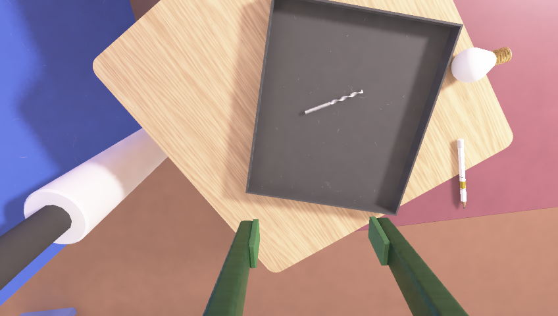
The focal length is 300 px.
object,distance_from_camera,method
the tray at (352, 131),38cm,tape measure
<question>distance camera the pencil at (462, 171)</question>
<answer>39cm</answer>
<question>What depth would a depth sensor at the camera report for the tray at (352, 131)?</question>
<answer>38cm</answer>
